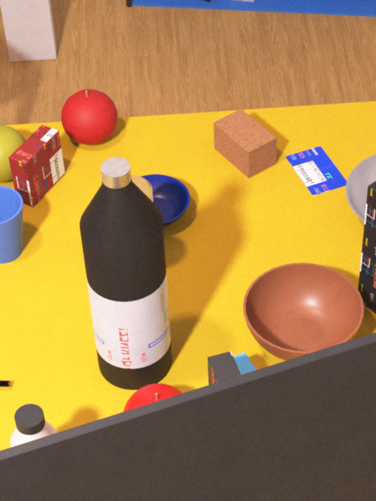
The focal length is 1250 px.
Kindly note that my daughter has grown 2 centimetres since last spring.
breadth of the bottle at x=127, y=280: 9 centimetres
